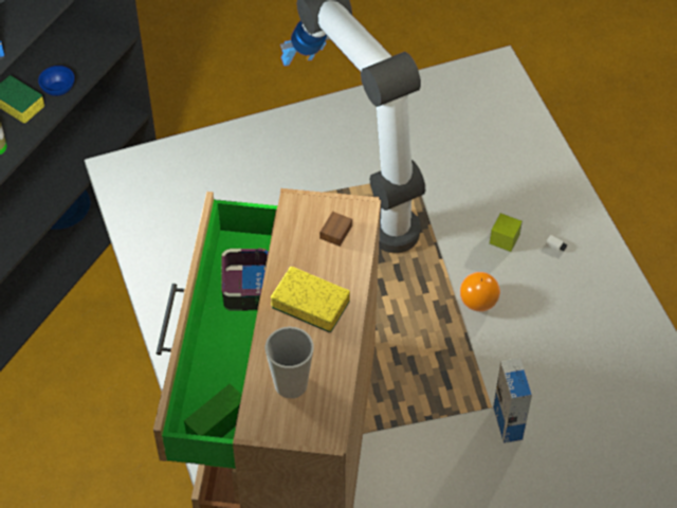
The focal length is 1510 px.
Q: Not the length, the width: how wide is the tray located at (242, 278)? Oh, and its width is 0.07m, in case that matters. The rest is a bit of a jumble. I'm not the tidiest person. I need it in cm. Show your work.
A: Real size ≈ 7.0 cm (as stated)
So the width is 7.0 cm.
